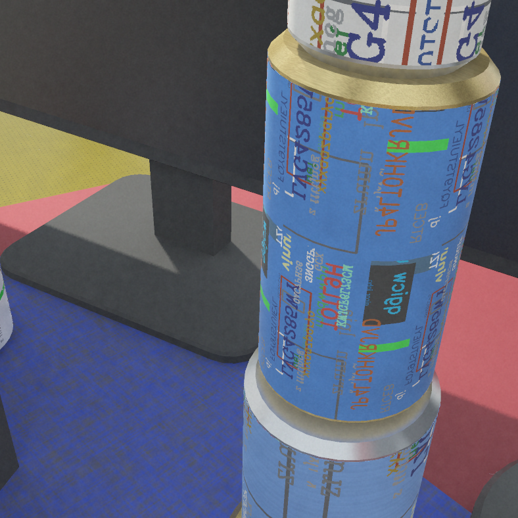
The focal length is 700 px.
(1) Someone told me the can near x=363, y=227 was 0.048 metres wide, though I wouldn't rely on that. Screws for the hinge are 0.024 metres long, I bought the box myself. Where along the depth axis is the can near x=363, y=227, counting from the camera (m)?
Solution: 0.193 metres
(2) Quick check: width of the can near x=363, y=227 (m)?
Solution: 0.061 metres
